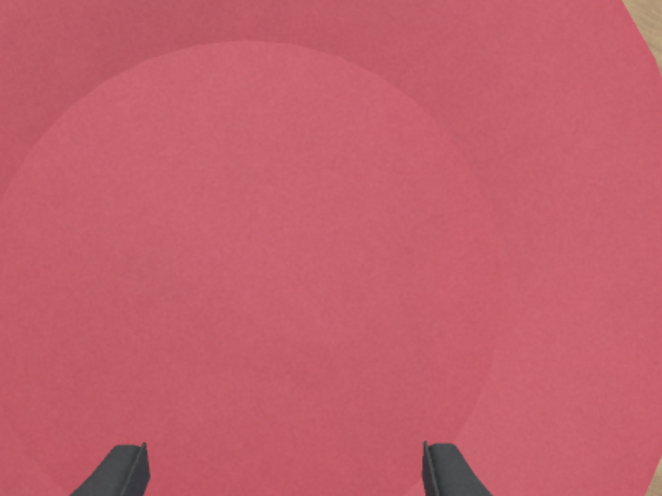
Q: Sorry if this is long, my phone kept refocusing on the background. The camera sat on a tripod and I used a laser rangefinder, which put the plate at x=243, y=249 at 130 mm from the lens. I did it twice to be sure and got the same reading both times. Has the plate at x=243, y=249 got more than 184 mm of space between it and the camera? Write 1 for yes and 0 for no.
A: 0
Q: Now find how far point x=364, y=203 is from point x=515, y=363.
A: around 49 mm
